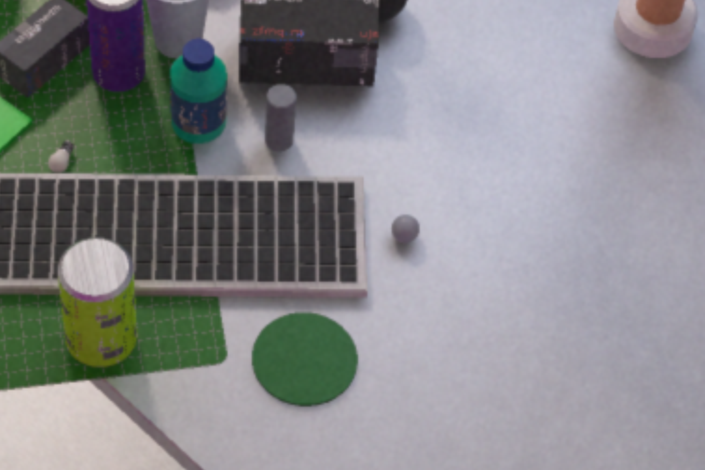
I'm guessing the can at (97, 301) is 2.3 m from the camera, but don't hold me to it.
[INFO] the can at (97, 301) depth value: 1.8 m
